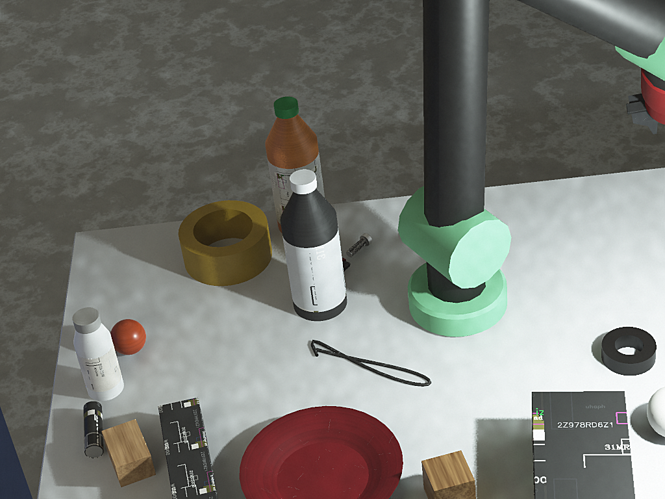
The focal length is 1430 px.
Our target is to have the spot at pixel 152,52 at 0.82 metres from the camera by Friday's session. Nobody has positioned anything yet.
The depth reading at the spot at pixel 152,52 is 3.73 metres.
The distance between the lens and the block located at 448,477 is 1.46 metres.
